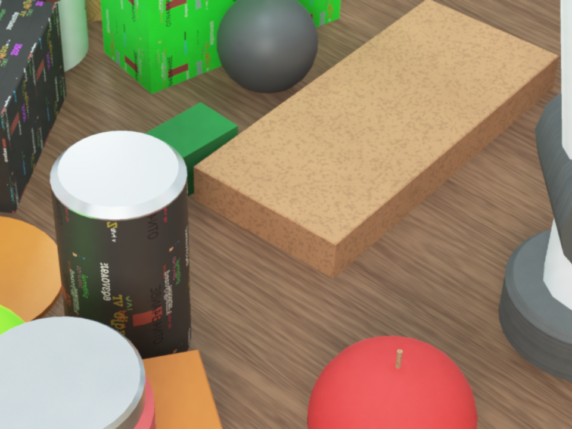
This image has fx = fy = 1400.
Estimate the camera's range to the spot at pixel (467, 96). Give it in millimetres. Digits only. 890
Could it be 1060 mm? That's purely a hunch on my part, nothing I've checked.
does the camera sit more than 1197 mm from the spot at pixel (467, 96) no
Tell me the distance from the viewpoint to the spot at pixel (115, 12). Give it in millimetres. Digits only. 924
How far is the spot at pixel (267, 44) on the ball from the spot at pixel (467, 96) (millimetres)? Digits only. 131
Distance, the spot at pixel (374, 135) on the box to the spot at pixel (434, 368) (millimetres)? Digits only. 238
